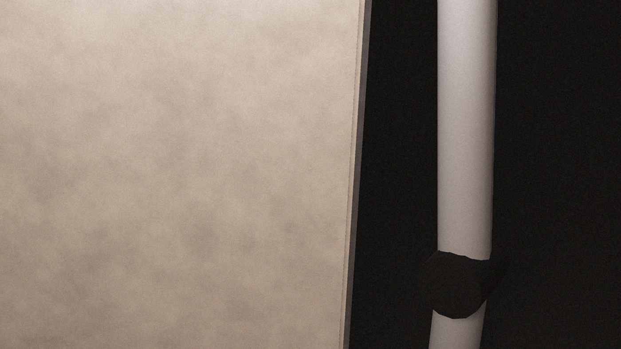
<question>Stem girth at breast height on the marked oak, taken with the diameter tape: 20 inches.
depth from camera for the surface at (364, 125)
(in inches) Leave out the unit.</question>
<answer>85.3</answer>
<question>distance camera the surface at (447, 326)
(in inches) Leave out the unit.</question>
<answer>50.3</answer>
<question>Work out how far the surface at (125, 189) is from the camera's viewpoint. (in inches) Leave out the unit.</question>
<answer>39</answer>
